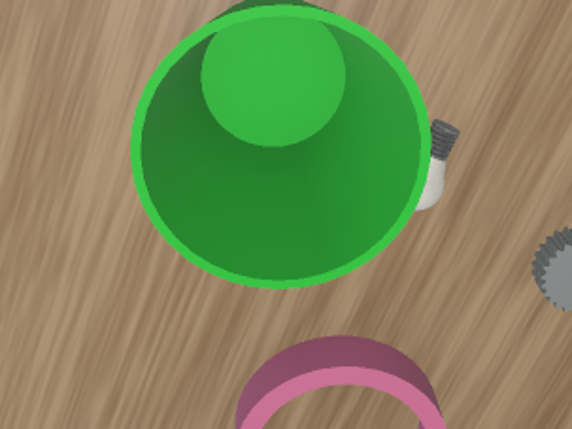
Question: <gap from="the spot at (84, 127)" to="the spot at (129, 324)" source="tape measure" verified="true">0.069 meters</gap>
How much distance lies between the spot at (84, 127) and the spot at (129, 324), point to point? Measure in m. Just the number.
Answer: 0.069

